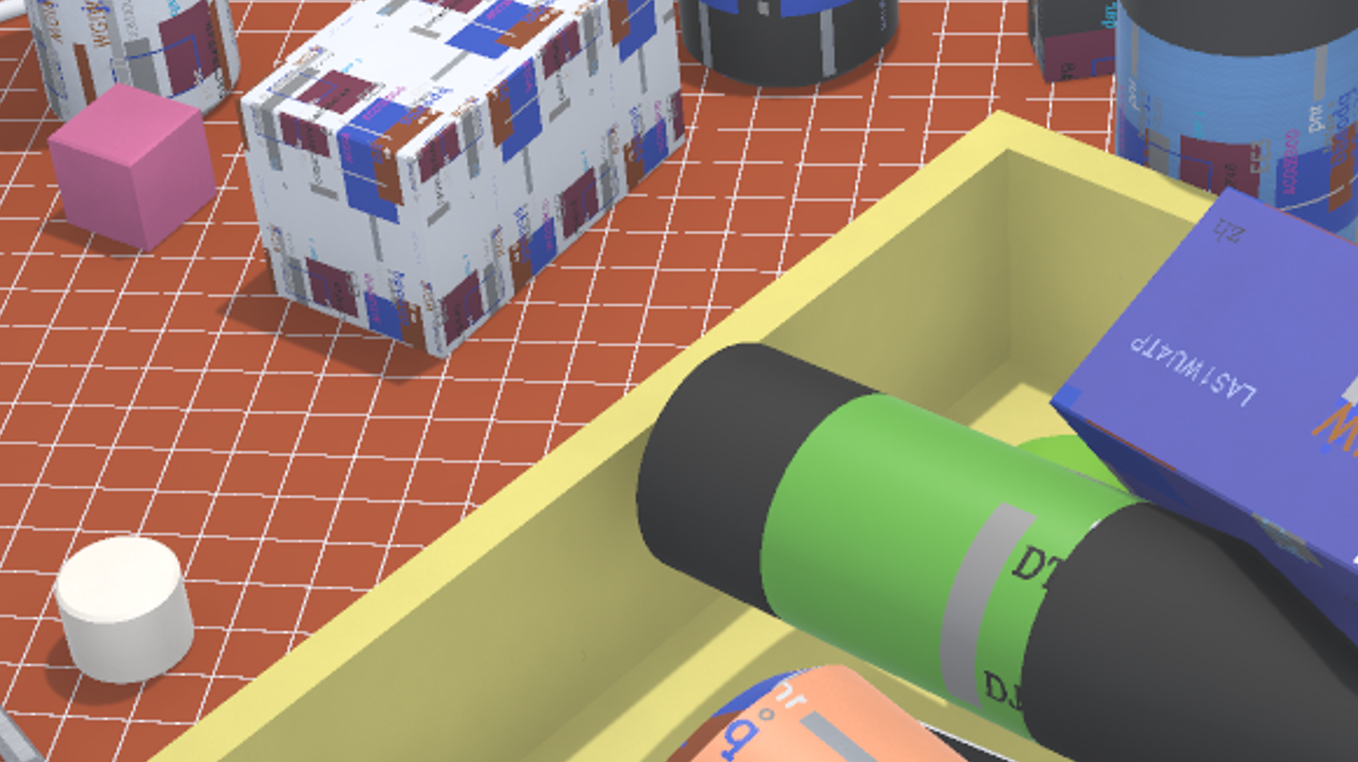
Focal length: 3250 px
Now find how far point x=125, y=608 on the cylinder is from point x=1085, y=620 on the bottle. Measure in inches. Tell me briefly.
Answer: They're about 10.6 in apart.
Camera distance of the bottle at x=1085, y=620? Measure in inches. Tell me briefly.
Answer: That's 27.6 in.
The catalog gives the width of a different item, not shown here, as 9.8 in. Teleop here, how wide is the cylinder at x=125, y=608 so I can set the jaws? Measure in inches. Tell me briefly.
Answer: I'd estimate 1.3 in.
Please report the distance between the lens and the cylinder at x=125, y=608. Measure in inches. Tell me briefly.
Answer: Looks like 33.9 in.
